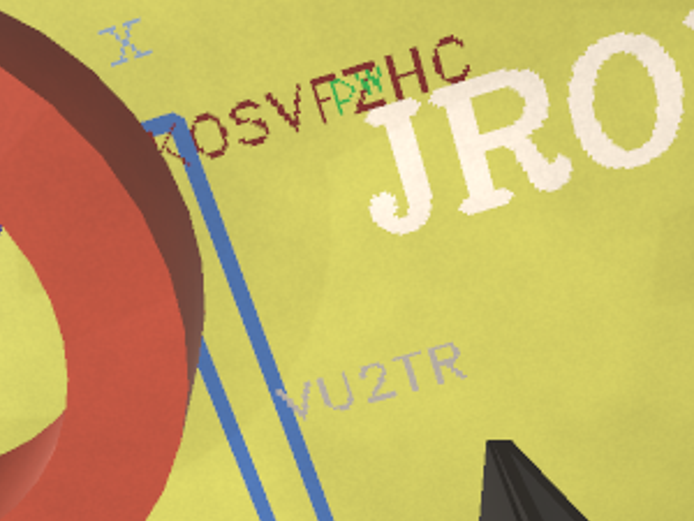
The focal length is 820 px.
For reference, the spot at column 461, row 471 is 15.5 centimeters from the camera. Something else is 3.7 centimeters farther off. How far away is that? 19.2 centimeters.
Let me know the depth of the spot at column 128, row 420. 12.1 centimeters.
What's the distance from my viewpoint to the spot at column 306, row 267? 13.7 centimeters.
